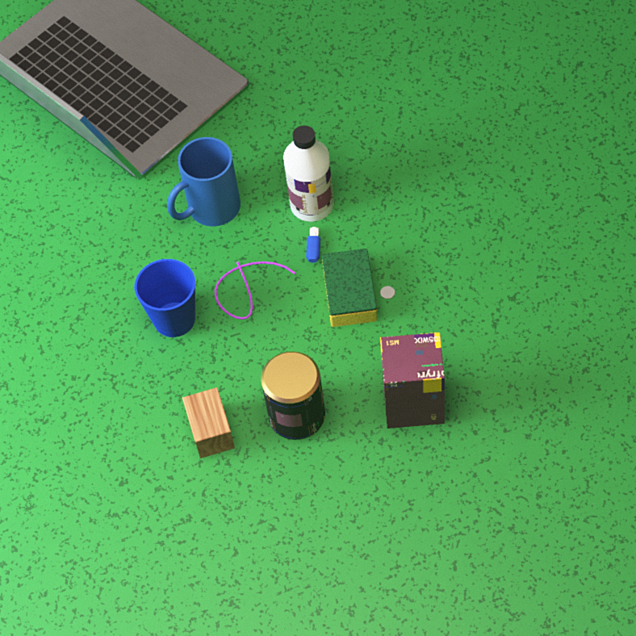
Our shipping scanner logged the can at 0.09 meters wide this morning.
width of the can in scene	0.09 meters.
